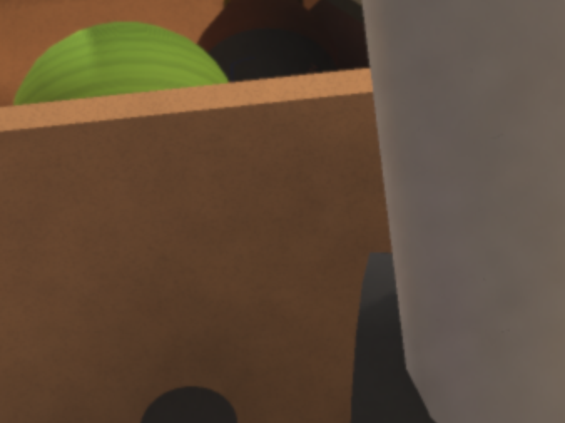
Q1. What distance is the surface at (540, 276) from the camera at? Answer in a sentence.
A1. The range from the camera to the surface at (540, 276) is 68.6cm.

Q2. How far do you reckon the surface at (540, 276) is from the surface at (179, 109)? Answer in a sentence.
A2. A straight line from the surface at (540, 276) to the surface at (179, 109) would be 19cm long.

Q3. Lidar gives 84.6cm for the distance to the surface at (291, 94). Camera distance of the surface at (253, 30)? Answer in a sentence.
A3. The surface at (253, 30) has a depth from the camera of 101.6cm.

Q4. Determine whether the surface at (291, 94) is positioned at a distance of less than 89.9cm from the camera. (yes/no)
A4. yes

